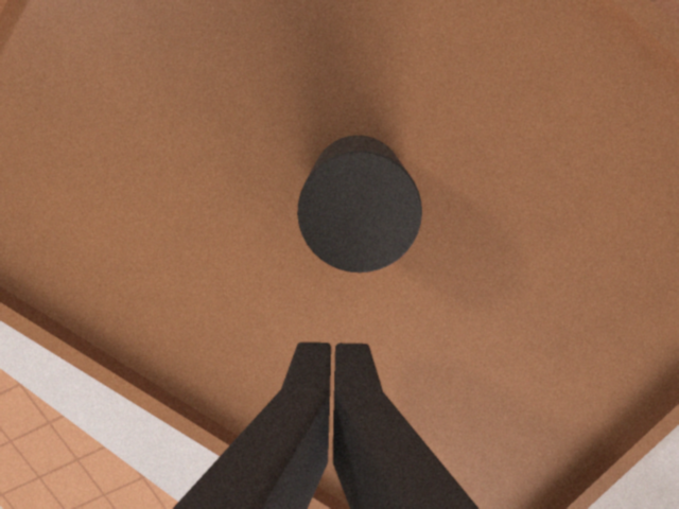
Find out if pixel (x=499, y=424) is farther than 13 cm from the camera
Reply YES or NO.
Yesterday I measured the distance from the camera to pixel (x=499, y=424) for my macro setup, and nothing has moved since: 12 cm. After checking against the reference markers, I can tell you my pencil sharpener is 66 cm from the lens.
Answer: NO
